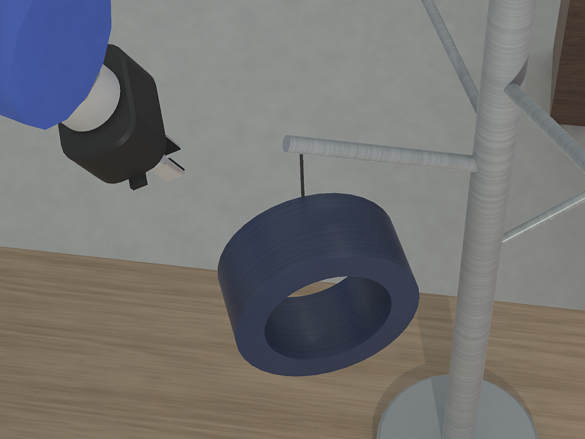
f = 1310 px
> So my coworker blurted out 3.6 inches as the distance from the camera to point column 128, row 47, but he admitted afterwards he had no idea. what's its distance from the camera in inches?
105 inches
